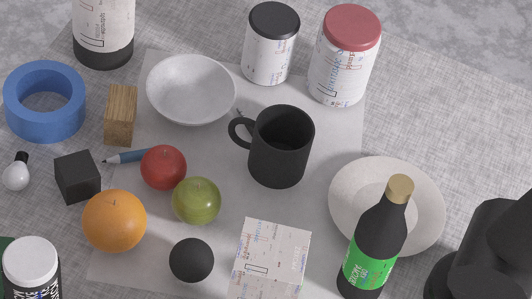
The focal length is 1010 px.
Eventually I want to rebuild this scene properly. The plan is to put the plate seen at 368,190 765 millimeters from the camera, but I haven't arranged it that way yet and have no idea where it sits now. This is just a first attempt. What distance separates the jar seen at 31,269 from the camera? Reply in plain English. Around 1126 millimeters.
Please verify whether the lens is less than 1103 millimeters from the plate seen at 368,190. No.
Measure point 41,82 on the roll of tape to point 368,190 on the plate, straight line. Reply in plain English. Roughly 481 millimeters.
